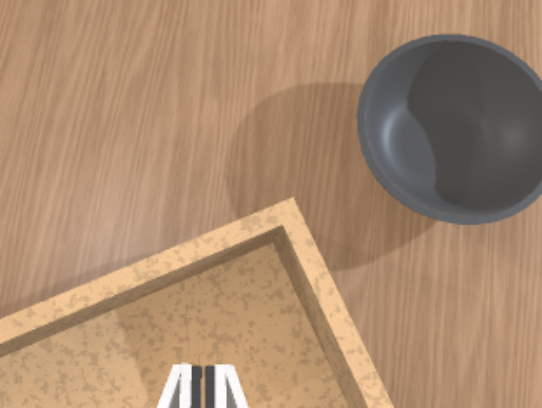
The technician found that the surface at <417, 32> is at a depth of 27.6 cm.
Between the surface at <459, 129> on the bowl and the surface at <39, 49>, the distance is 18.5 cm.
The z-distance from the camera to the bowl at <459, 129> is 26.1 cm.
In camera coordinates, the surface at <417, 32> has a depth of 27.6 cm.
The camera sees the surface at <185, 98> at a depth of 25.6 cm.
